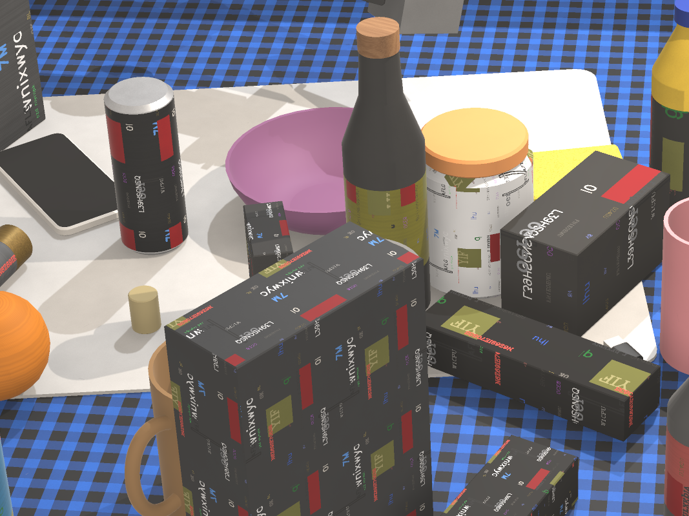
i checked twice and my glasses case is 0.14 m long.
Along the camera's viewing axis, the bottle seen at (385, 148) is 1.6 m out.
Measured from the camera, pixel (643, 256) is 1.7 m away.
